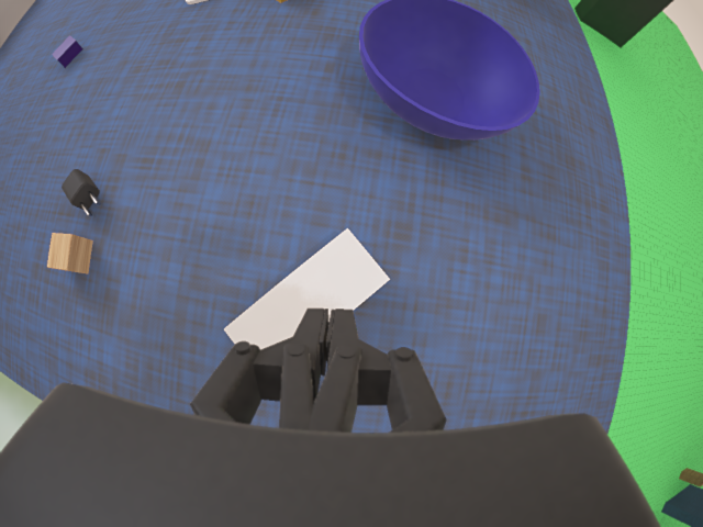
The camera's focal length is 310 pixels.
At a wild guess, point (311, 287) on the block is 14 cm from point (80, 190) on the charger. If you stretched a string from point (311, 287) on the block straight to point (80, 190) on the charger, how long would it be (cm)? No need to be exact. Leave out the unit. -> 22
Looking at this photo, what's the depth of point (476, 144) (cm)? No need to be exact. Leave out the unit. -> 25
